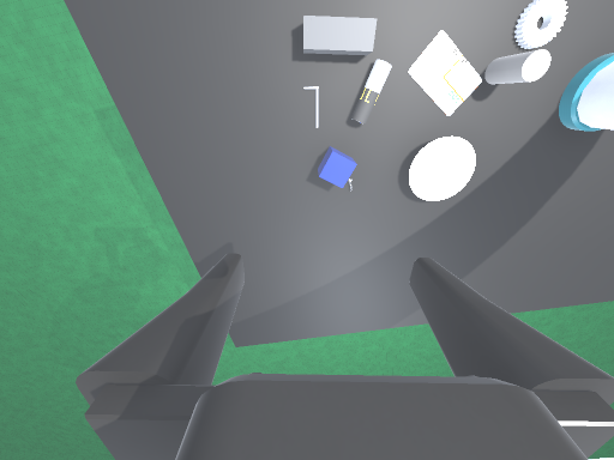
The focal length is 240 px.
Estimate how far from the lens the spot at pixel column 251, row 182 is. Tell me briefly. It's about 14.7 inches away.
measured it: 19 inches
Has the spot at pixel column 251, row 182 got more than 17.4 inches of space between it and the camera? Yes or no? yes
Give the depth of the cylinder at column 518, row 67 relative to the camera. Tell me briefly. 13.2 inches.
